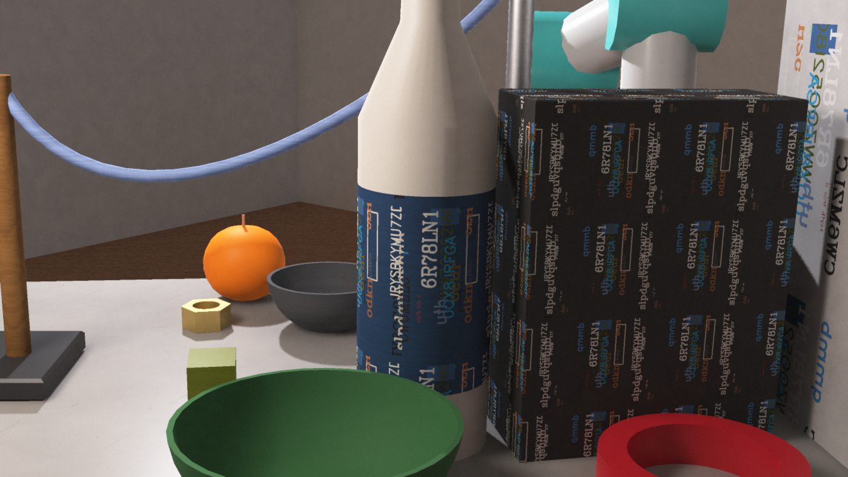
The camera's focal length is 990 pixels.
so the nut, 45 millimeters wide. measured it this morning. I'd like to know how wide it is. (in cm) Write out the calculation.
Real size = 4.5 cm, as given
So the width is 4.5 cm.
